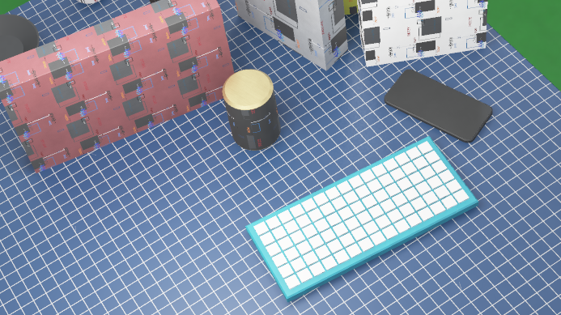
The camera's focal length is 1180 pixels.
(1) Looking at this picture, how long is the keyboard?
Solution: Looks like 0.3 m.
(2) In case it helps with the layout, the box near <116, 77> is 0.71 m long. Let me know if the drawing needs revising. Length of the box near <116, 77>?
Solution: It's 0.71 m long.
